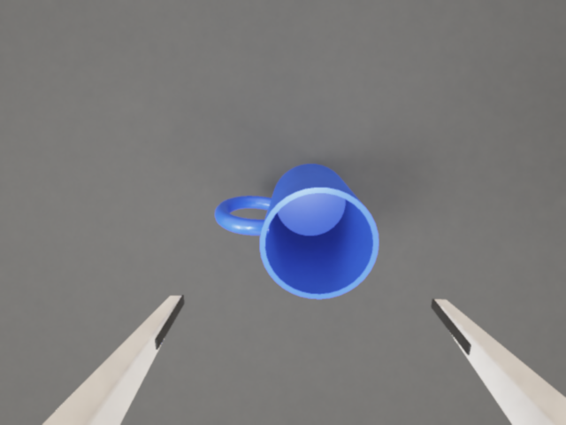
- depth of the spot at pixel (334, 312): 32 centimeters.
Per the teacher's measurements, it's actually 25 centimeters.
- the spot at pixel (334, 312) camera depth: 25 centimeters.
